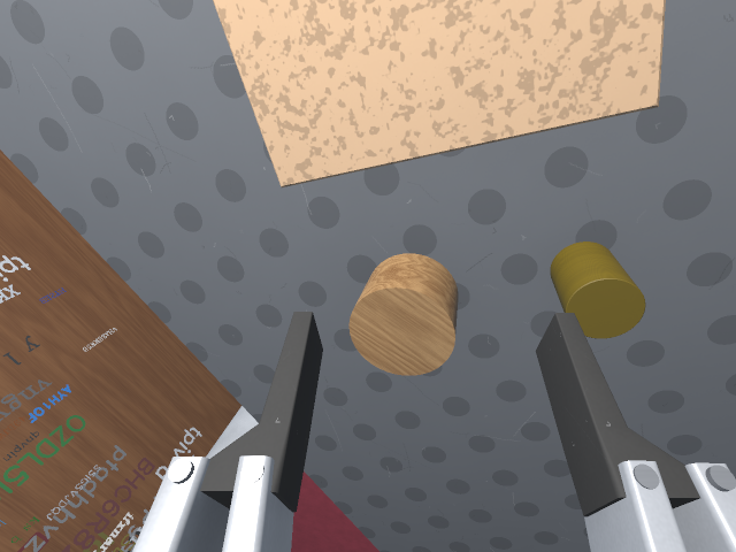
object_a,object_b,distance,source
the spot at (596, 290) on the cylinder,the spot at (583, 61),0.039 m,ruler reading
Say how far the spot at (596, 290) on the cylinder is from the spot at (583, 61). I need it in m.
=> 0.039 metres
